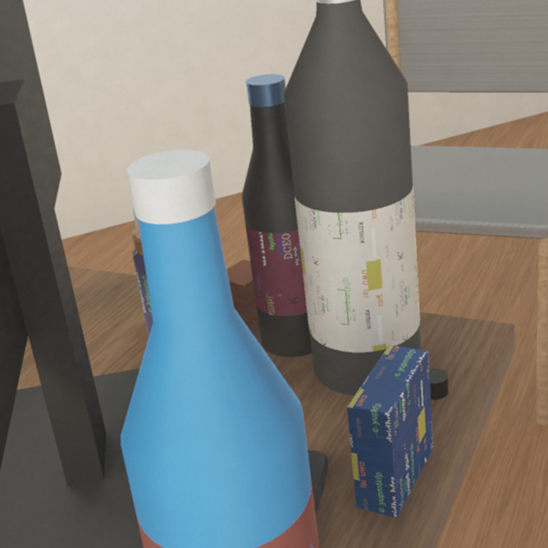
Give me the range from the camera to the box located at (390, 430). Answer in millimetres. ~549 millimetres
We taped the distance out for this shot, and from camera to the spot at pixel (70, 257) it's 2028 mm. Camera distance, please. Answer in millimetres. 2028 millimetres
